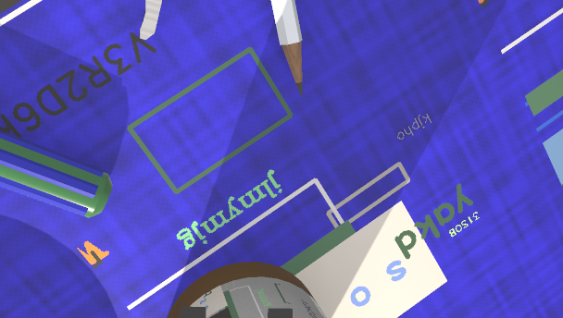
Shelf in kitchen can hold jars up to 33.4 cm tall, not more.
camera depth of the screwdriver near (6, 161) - 20.4 cm
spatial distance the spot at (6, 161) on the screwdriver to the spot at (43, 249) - 4.3 cm
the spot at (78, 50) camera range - 21.8 cm
